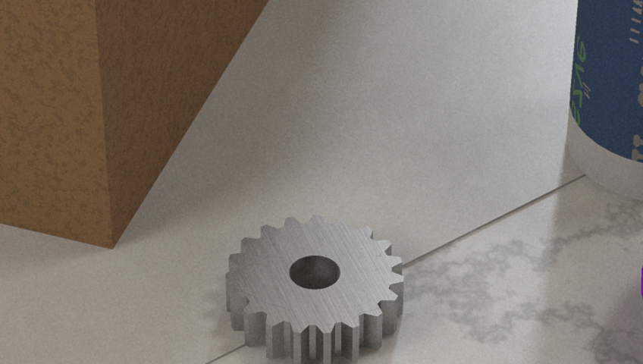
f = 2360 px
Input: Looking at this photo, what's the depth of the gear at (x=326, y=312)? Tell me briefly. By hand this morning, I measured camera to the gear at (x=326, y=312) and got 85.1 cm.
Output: 85.1 cm, going by the figure you gave.
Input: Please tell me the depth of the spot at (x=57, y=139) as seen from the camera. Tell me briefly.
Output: Depth: 87.7 cm.
